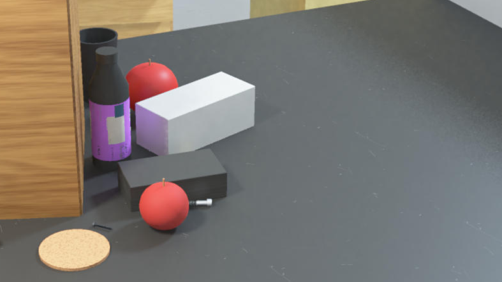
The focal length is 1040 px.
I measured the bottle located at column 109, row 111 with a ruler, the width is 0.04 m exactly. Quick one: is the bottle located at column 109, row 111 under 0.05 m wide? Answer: yes
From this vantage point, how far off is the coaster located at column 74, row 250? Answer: 0.94 m
